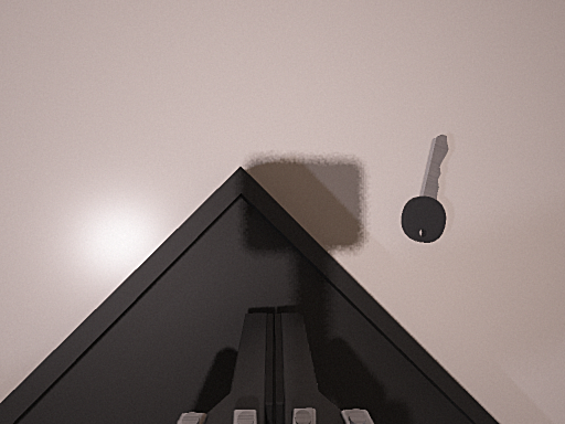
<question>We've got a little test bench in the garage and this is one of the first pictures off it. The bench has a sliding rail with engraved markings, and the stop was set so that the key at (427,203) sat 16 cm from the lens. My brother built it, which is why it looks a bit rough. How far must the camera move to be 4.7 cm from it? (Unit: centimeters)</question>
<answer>It works out to 11.3 cm.</answer>
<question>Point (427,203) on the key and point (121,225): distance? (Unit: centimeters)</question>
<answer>Straight line: 13.8 cm.</answer>
